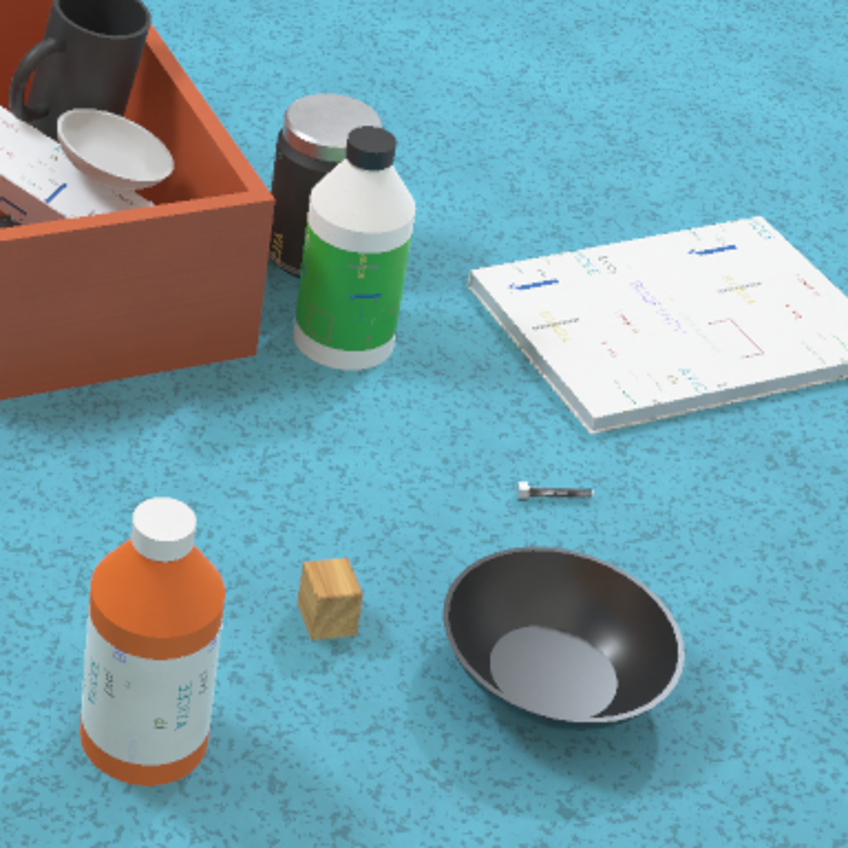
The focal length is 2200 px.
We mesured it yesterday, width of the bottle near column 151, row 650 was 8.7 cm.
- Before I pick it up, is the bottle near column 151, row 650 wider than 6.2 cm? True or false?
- true
